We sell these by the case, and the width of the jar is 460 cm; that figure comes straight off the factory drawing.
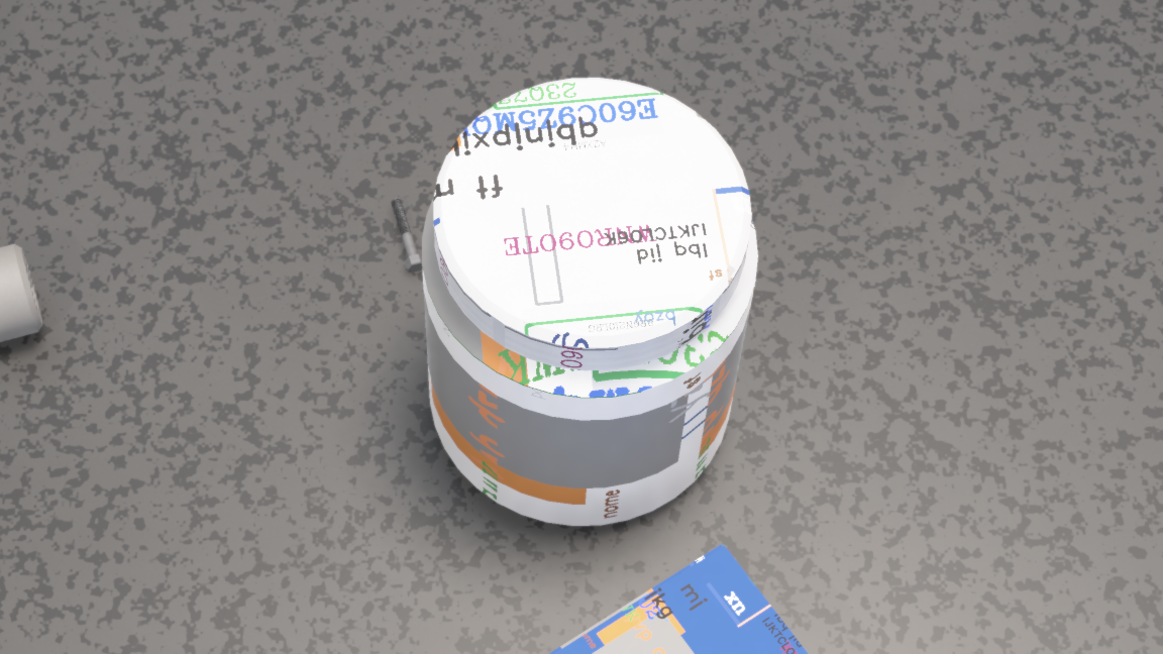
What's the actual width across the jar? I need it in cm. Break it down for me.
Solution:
460 cm can't be right, so I'll go by the picture.
Distance ≈ 54.3 cm
Edges: (424, 301), (750, 301)
Size in pixels = 750 − 424 = 326 px
Focal length ≈ 2280 px
True size = distance × size in pixels ÷ focal length = 54.3 × 326 ÷ 2280 = 7.8 cm
